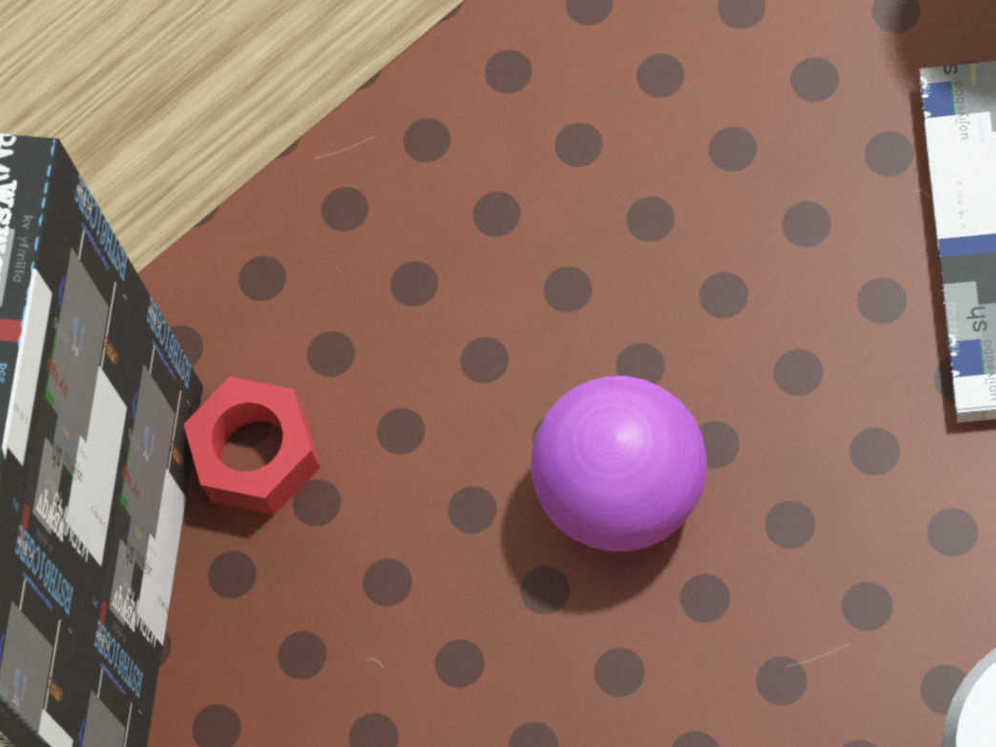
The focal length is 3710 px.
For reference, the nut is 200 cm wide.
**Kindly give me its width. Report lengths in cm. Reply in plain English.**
About 4 cm, going by the photo. Is 200 cm a typo?

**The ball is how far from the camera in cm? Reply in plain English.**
117.5 cm or so.

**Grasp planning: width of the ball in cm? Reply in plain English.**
Just about 5.6 cm.

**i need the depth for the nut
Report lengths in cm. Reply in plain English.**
Depth: 124.5 cm.

